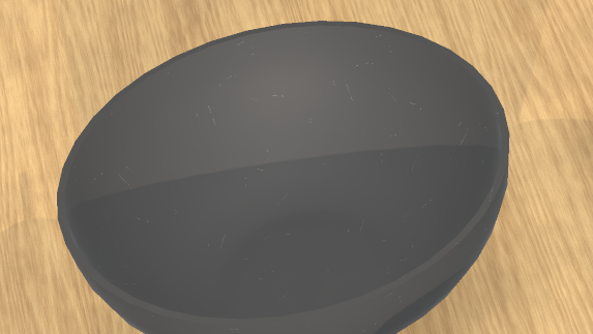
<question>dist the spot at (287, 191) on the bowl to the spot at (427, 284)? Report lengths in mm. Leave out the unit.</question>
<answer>134</answer>
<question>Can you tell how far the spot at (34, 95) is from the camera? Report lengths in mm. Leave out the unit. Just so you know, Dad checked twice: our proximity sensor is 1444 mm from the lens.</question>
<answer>1247</answer>
